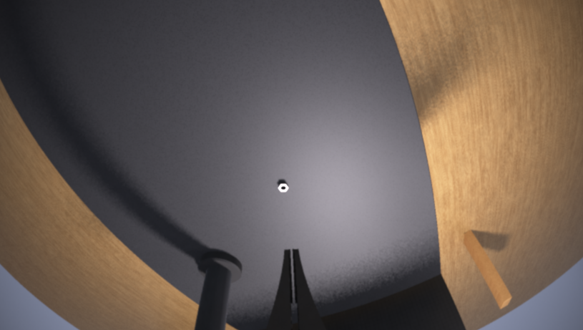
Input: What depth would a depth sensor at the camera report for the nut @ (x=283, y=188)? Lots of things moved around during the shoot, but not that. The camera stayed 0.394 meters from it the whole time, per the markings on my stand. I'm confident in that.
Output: 0.394 meters
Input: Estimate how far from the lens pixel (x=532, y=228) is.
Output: ~1.53 meters
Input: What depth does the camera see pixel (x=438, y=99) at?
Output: ~0.962 meters
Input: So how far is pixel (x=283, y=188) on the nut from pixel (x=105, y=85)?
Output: ~0.309 meters
